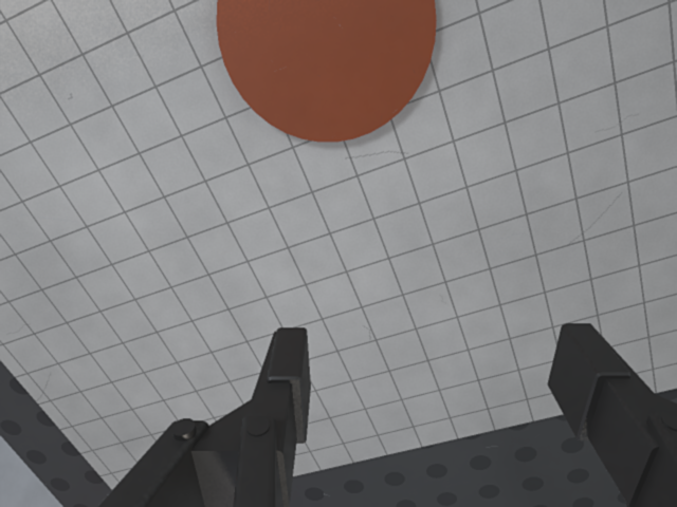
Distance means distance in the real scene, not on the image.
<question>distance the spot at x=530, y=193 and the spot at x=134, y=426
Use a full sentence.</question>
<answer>The 3D distance between the spot at x=530, y=193 and the spot at x=134, y=426 comes to 27.6 centimeters.</answer>
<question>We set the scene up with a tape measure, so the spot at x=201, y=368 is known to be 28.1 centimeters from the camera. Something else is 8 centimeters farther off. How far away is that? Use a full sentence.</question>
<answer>It works out to 36.1 centimeters.</answer>
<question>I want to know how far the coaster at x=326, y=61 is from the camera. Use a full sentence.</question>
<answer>The distance from the camera to the coaster at x=326, y=61 is 19.9 centimeters.</answer>
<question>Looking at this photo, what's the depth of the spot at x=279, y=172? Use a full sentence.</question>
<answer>The spot at x=279, y=172 is at a depth of 22.5 centimeters.</answer>
